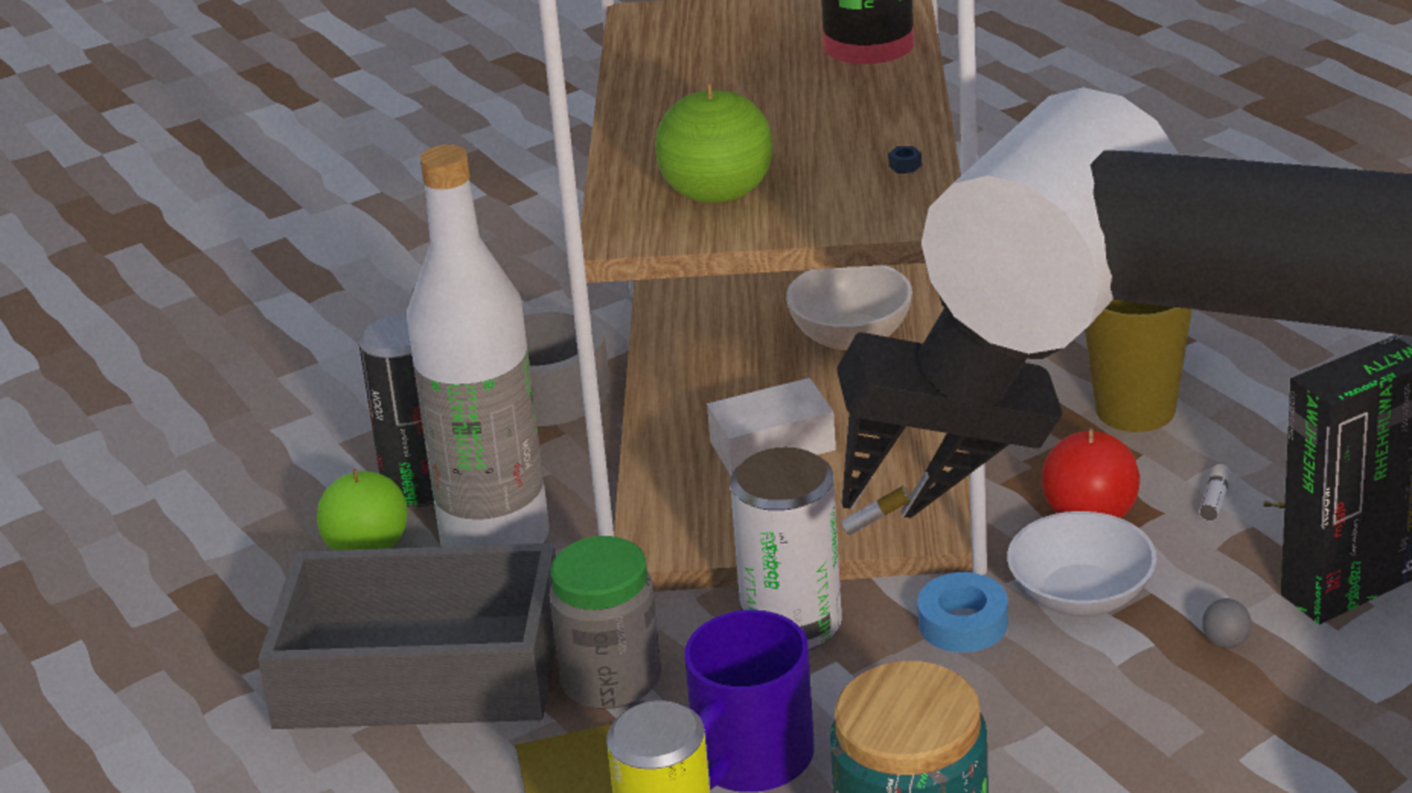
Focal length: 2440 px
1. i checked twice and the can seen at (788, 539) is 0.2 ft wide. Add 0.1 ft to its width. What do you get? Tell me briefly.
That would be 0.3 ft.
